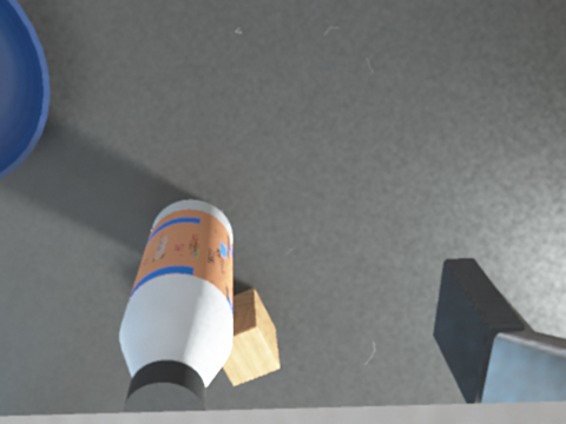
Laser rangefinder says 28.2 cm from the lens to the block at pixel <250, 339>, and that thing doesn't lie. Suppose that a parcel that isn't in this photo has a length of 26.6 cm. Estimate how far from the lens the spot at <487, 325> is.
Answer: The spot at <487, 325> is at a depth of 9.1 cm.
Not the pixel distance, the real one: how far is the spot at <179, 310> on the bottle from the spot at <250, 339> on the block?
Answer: The vector from the spot at <179, 310> on the bottle to the spot at <250, 339> on the block has a length of 9 cm.
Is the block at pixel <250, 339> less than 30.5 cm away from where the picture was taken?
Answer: yes
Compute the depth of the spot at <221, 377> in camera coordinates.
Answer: The distance from the camera to the spot at <221, 377> is 33.7 cm.
